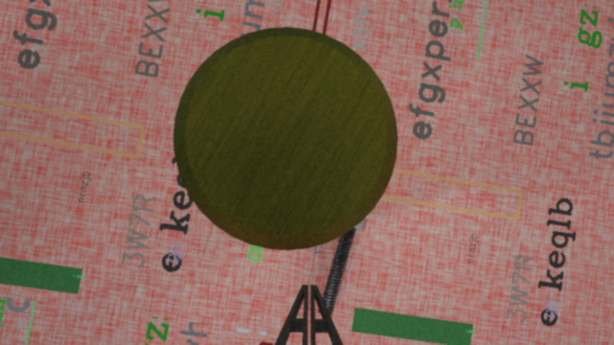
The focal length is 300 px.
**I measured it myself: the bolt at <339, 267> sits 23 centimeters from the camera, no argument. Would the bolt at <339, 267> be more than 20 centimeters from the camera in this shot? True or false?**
true

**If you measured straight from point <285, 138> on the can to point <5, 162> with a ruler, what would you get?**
The 3D distance between point <285, 138> on the can and point <5, 162> comes to 27 centimeters.

